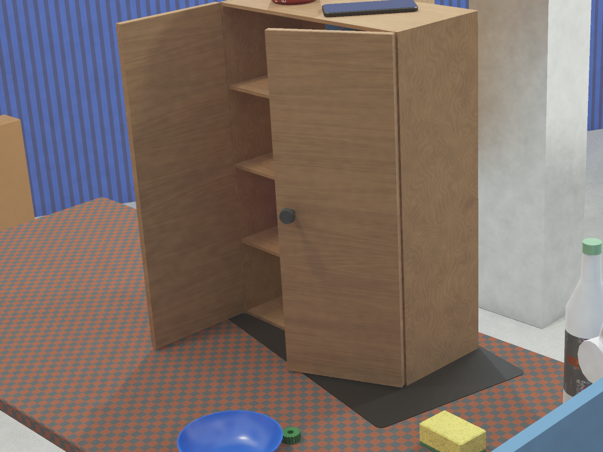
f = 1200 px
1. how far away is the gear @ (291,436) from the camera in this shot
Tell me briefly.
It's about 1.94 meters away.
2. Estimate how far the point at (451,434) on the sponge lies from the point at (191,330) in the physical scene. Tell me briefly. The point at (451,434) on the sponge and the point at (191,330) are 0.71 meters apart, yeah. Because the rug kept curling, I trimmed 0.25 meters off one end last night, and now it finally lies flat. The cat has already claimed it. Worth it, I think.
I'll go with the given 0.71 meters.
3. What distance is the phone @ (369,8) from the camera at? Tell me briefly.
Depth: 2.21 meters.
